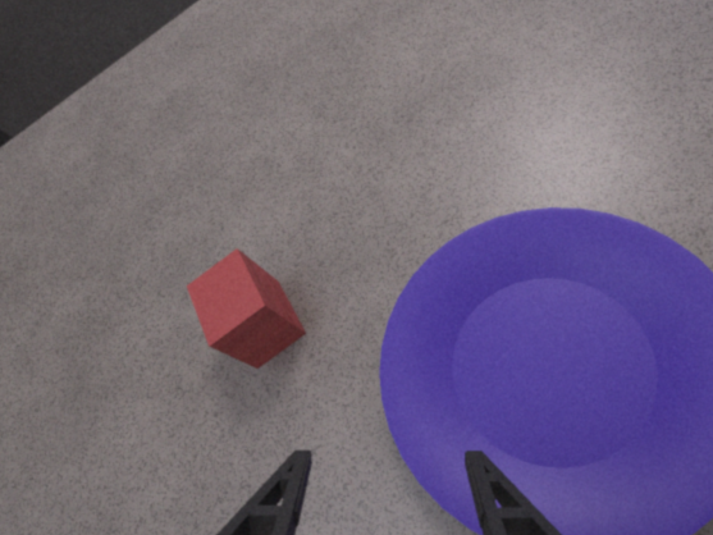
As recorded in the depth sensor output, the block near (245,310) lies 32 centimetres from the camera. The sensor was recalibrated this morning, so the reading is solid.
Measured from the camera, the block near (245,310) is 32 centimetres away.
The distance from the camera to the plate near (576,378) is 27 centimetres.
